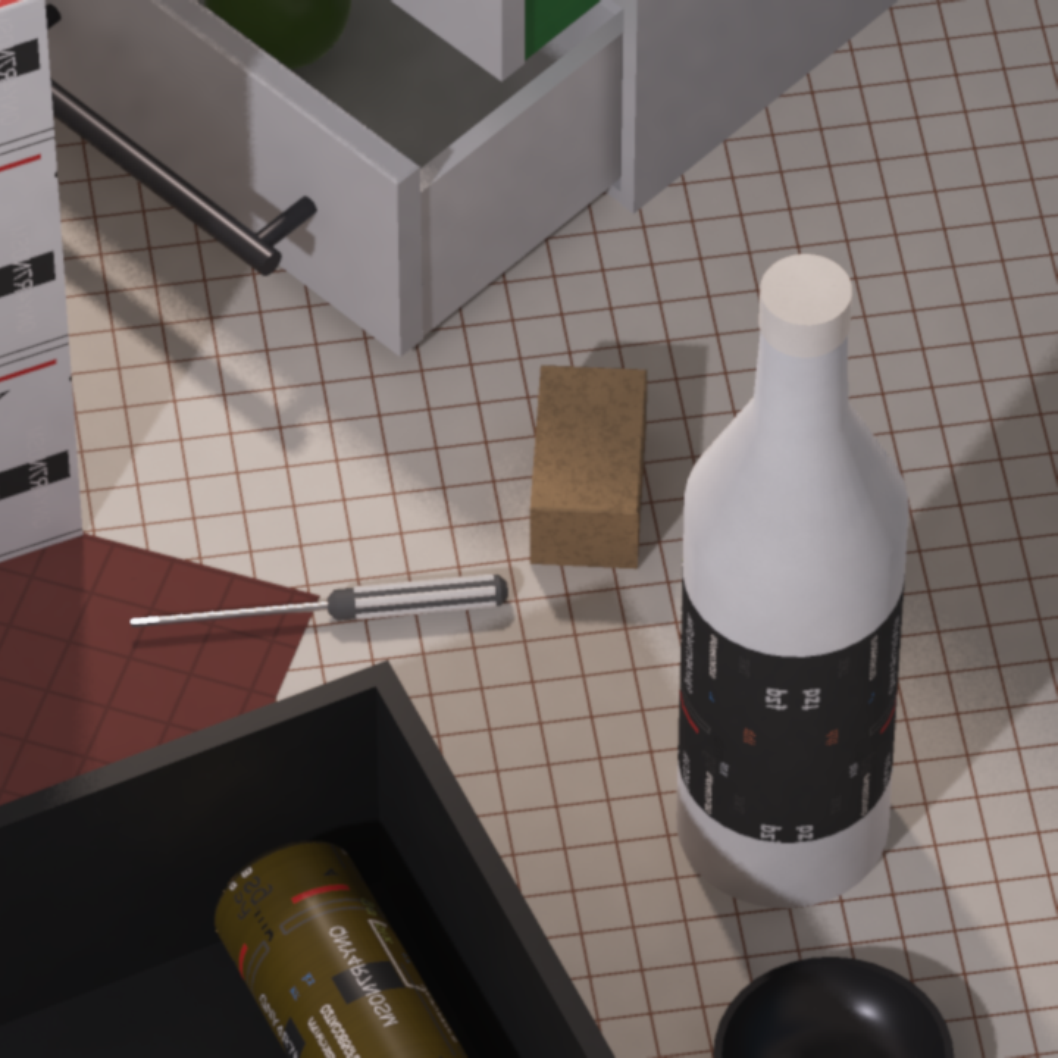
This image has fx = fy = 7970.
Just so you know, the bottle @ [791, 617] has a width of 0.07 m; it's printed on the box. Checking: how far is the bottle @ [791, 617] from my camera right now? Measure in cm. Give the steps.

True span ~ 7.0 cm, as given
Opposite edges: (682, 577), (902, 584)
Span in the image = sqrt((902 - 682)**2 + (584 - 577)**2) = 220 px
Distance = focal length * true span / span in the image = 7970 * 7.0 / 220 = 253.6 cm
